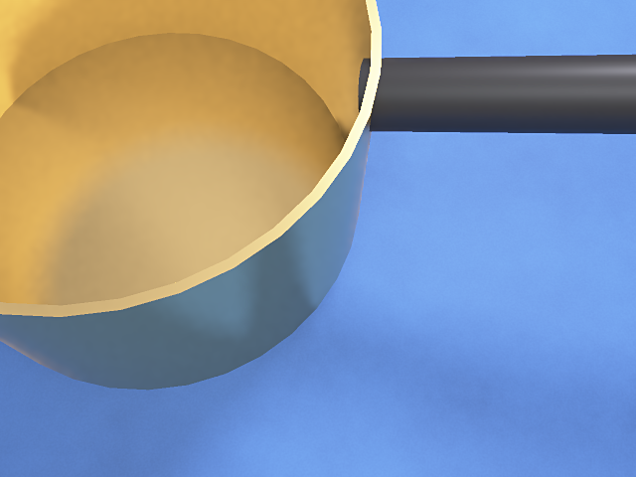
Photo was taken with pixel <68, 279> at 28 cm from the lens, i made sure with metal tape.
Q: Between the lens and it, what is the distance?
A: According to the information above, 28 cm.
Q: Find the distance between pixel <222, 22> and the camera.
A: It's 31.8 cm away.
